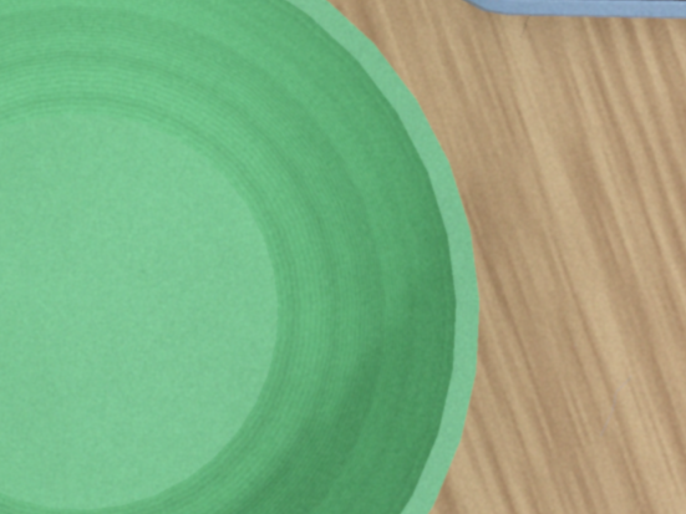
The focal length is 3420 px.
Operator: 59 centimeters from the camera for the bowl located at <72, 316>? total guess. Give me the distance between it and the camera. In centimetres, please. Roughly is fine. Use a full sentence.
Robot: Relative to the camera, the bowl located at <72, 316> sits at a depth of 47 centimeters.
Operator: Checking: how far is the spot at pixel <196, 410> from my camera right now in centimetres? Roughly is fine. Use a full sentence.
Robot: The range from the camera to the spot at pixel <196, 410> is 47 centimeters.
